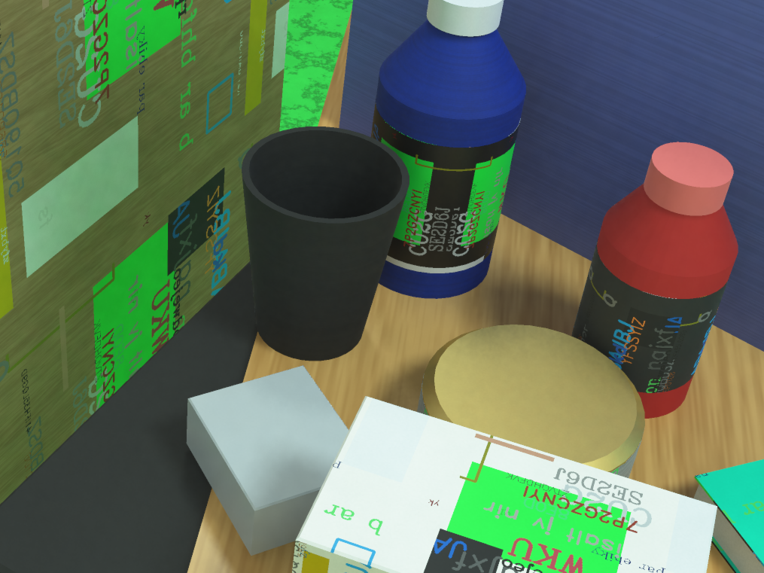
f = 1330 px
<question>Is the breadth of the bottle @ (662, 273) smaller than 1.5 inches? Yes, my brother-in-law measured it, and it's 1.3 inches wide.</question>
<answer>yes</answer>
